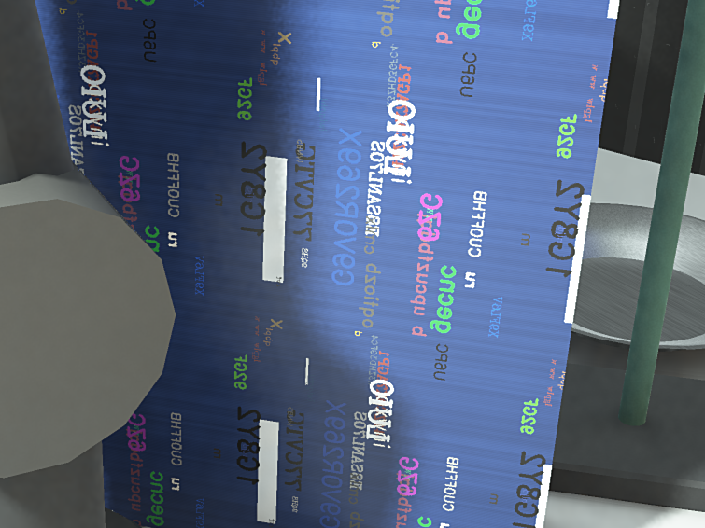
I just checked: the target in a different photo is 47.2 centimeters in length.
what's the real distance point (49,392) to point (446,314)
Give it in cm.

15.2

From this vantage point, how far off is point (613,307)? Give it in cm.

70.8

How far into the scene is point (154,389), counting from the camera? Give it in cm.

49.6

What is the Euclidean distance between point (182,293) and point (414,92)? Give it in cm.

11.6

